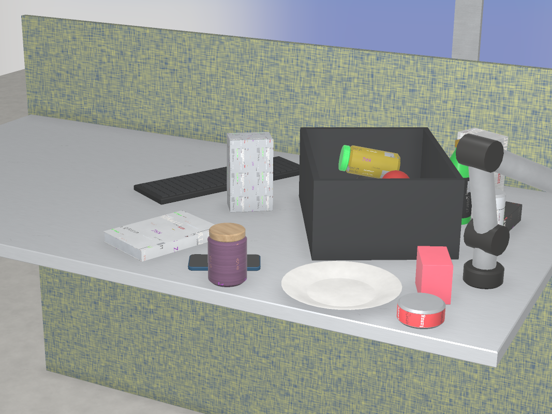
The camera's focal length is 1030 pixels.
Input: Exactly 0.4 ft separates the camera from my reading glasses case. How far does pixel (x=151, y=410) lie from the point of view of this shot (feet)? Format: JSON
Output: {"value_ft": 10.6}
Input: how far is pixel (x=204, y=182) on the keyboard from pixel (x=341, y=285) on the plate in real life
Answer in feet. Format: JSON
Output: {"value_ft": 2.1}
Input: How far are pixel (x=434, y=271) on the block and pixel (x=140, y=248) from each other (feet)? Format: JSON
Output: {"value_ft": 2}
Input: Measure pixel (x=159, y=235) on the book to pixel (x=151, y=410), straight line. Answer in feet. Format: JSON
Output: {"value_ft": 4.1}
